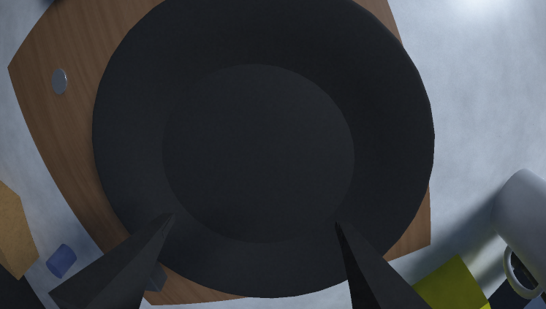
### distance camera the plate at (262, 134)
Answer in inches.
approximately 6.2 inches

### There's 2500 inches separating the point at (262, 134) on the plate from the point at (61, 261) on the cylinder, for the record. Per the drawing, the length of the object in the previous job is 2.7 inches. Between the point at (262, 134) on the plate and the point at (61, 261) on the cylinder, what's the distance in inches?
That 2500 inches doesn't fit this picture. I'd estimate 12.1 inches.

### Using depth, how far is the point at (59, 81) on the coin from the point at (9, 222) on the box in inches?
approximately 9.6 inches

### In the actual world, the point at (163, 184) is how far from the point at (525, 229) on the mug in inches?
approximately 12.3 inches

